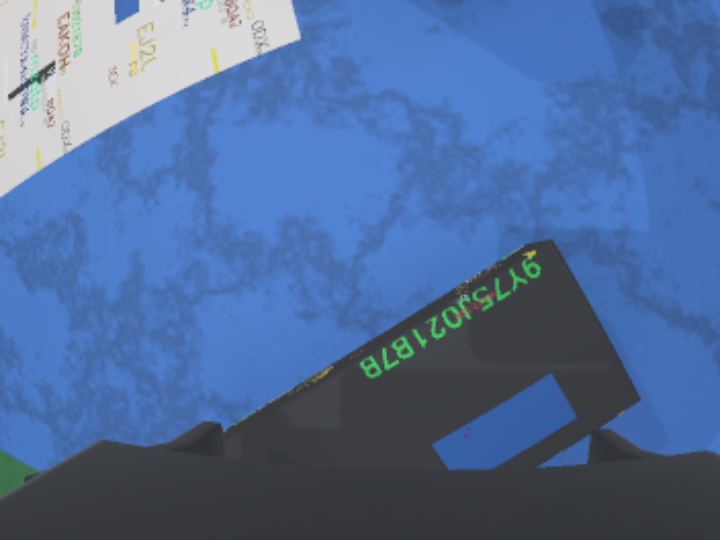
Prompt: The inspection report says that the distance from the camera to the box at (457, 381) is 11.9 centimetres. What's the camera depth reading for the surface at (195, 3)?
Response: 17.5 centimetres.

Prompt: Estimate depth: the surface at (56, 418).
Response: 19.2 centimetres.

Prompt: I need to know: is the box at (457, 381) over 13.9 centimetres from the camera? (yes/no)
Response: No.

